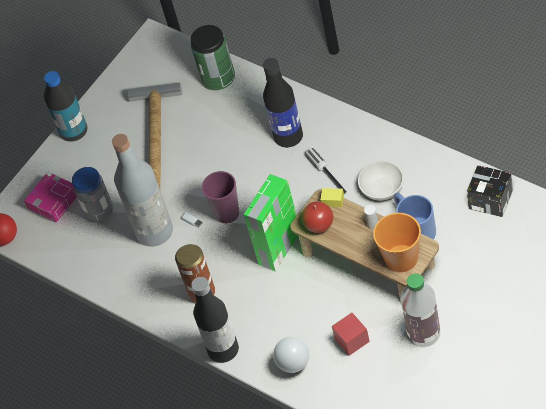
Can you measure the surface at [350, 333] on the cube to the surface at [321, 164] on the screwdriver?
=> The distance is about 0.41 m.
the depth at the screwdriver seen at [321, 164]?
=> I'd estimate 3.46 m.
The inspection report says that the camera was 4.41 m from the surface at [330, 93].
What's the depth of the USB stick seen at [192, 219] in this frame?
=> 3.45 m.
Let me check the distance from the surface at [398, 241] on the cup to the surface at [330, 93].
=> 1.23 m
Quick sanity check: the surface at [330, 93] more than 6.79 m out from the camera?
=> no
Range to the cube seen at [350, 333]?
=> The camera is 3.2 m from the cube seen at [350, 333].
